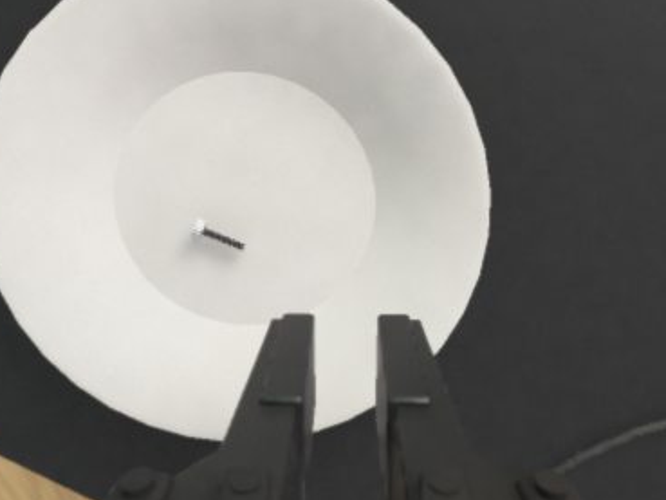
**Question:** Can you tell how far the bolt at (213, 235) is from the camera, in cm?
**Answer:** 18.5

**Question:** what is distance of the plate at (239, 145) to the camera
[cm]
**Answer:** 17.9

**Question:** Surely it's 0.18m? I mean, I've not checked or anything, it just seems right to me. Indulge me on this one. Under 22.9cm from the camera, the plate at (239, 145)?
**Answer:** yes

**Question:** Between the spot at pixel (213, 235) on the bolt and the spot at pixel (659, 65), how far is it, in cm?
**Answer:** 15.9

